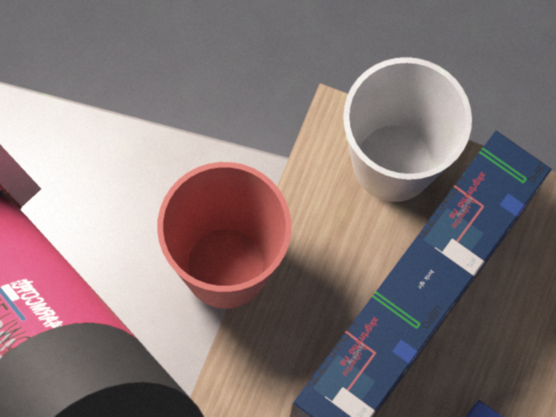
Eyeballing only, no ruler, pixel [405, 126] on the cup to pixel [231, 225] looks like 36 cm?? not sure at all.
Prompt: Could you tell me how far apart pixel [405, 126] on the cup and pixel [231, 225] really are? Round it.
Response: The distance from pixel [405, 126] on the cup to pixel [231, 225] is 12 cm.

